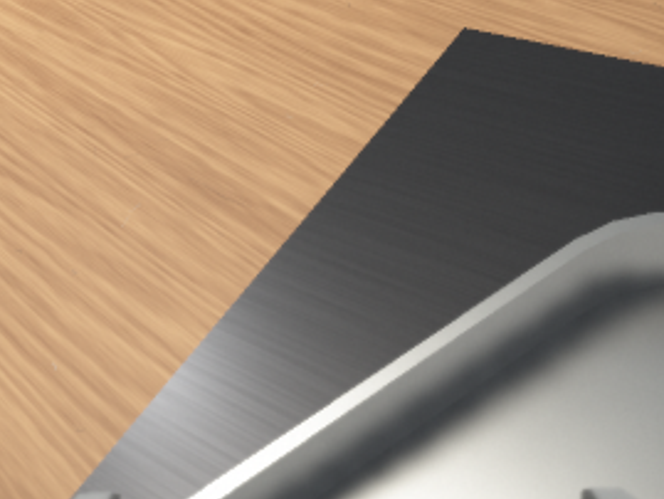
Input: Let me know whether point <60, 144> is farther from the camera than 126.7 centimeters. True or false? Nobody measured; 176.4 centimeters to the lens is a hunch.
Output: false
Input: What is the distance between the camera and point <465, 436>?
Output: 24.3 centimeters
